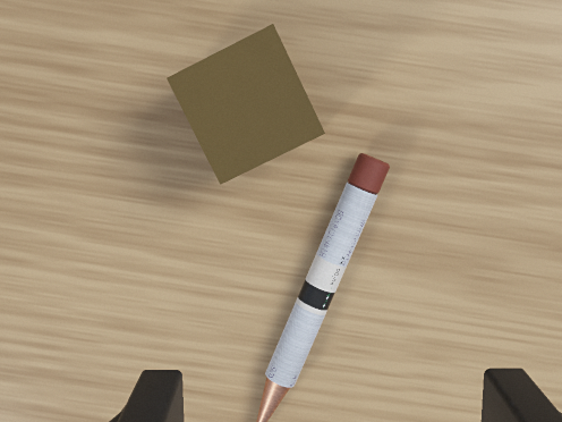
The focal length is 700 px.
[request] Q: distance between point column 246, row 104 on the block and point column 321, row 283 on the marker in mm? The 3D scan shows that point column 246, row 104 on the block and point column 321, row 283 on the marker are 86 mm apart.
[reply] 86
